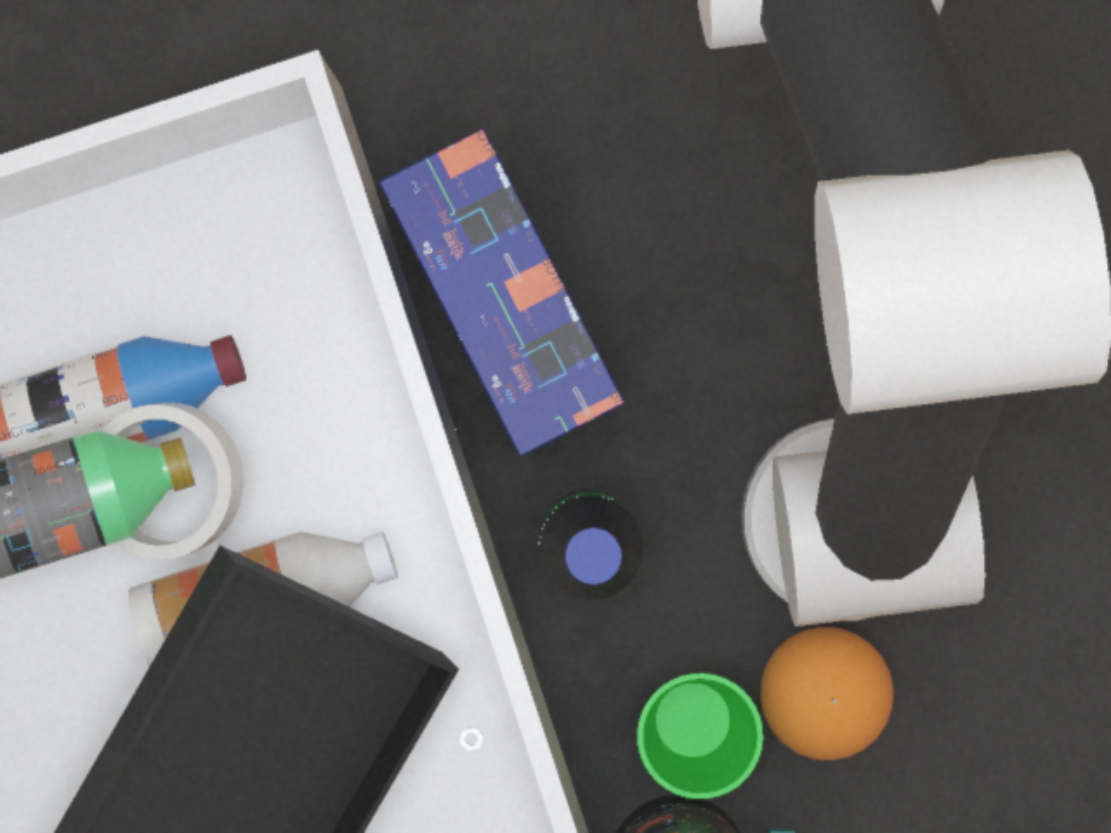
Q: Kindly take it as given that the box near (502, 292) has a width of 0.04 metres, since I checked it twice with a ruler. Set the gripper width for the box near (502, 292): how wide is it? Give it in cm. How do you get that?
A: Actual size ≈ 4.0 cm, as given
No estimate is needed, so the answer is 4.0 cm.
